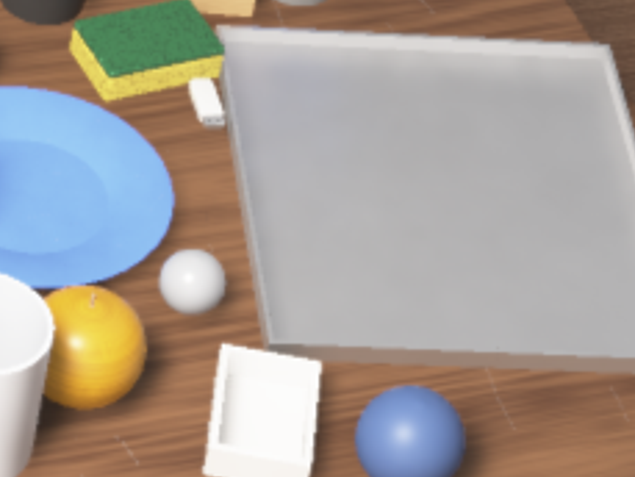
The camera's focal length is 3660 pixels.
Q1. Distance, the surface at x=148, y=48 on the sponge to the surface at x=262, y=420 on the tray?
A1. Approximately 0.33 metres.

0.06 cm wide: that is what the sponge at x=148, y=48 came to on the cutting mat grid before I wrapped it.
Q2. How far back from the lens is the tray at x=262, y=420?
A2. Approximately 2.31 metres.

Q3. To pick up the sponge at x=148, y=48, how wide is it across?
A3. It looks closer to 0.06 metres, so I'd double-check that 0.06 cm.

